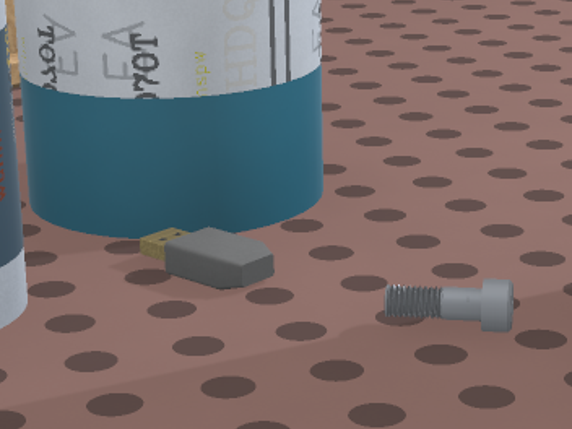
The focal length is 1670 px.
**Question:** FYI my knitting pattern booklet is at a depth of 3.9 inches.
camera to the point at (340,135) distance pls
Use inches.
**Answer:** 22 inches

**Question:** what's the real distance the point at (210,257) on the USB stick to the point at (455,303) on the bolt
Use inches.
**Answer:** 3 inches

